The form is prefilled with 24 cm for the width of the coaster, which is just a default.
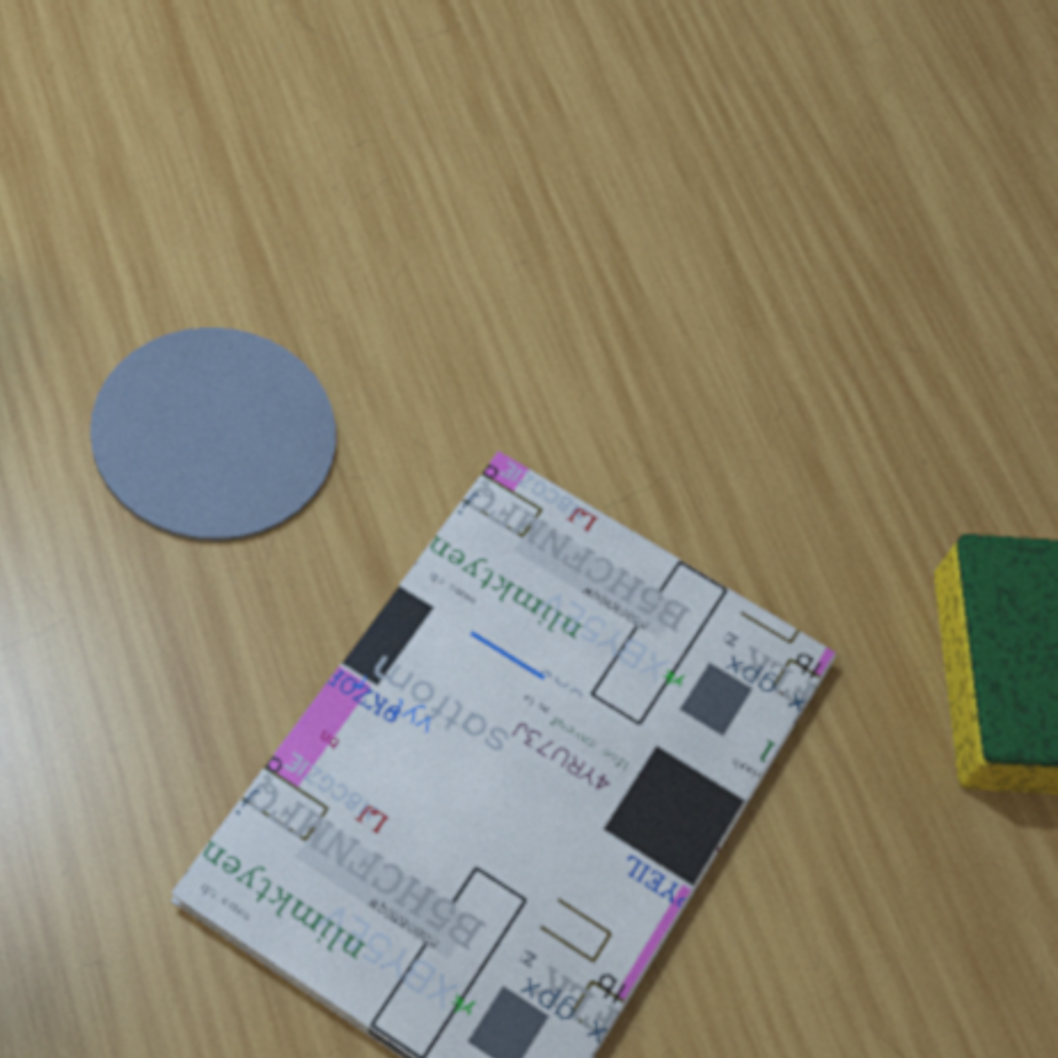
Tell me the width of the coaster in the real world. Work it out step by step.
Depth ≈ 80.6 cm
Endpoints: (90, 435), (333, 435)
Apparent size = 333 − 90 = 243 px
Focal length ≈ 2070 px
Real size = depth × apparent size ÷ focal length = 80.6 × 243 ÷ 2070 = 9.5 cm
